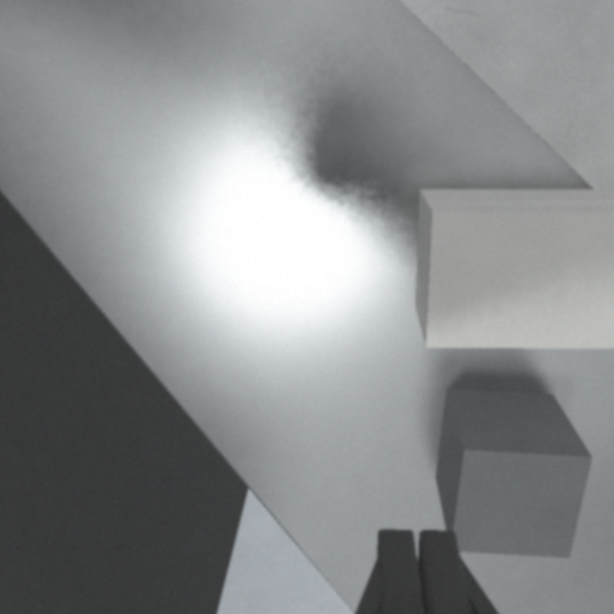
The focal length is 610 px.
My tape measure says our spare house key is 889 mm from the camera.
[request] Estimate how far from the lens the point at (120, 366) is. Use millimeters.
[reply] about 593 mm
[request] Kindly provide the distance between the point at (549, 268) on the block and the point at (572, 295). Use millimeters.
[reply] about 11 mm
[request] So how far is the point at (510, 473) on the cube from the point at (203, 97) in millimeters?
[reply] about 159 mm
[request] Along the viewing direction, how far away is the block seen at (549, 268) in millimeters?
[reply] about 176 mm
